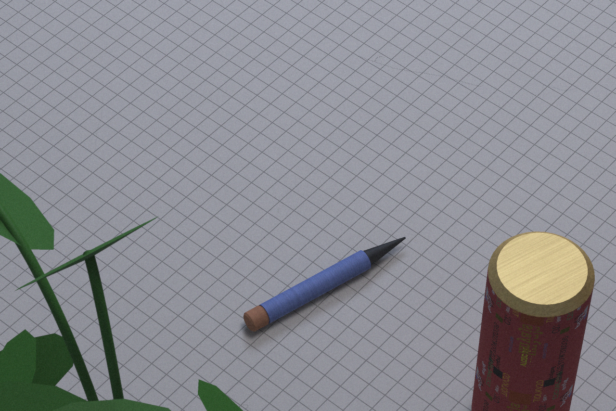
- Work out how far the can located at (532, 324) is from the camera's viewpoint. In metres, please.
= 0.896
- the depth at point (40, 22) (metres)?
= 1.204
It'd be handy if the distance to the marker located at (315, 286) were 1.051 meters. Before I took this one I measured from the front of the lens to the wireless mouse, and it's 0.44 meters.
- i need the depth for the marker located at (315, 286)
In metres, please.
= 1.05
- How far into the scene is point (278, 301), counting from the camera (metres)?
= 1.042
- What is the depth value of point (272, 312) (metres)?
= 1.039
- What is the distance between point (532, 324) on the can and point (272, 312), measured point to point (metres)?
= 0.195
